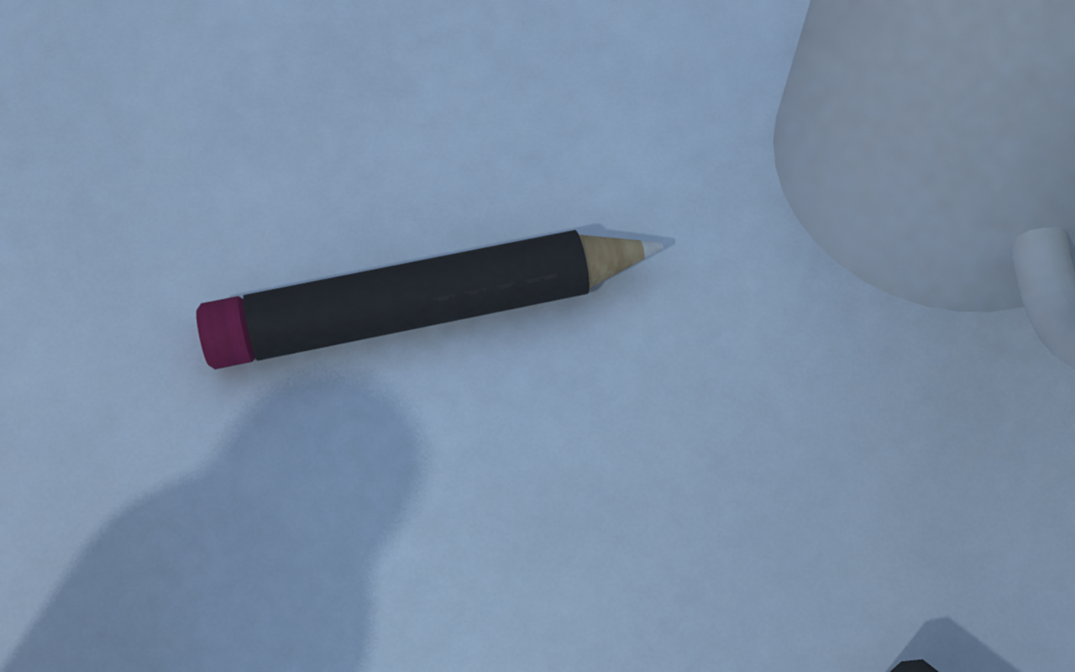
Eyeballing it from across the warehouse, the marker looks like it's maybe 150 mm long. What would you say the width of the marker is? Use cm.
1.2

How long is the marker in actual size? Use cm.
9.1

